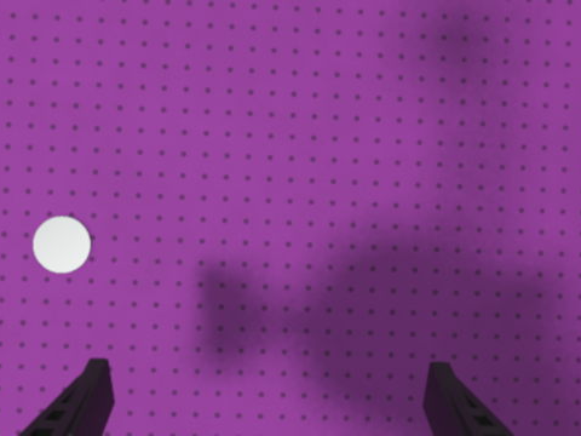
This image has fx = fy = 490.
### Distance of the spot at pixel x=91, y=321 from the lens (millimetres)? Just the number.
221

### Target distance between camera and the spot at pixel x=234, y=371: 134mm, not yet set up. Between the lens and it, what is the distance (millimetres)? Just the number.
227

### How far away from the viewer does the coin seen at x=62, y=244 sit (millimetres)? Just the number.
218

